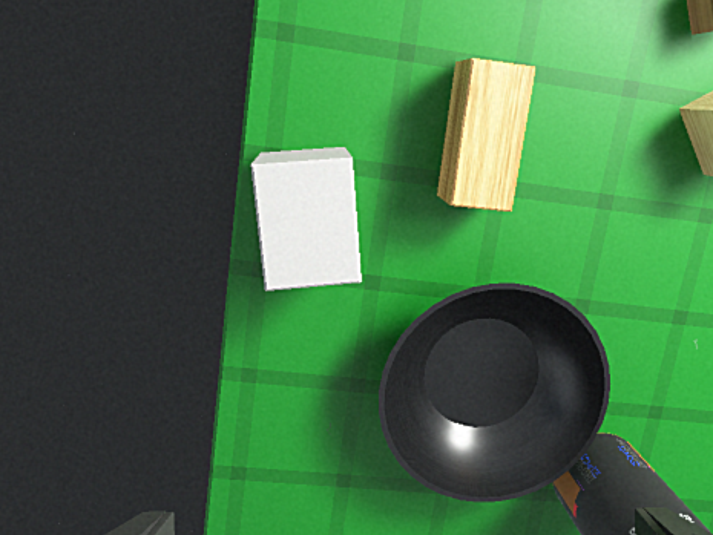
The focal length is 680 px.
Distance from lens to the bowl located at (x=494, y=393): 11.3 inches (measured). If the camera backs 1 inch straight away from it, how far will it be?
12.3 inches
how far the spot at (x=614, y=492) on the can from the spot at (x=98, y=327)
32 inches
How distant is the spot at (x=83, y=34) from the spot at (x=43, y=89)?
3.3 inches
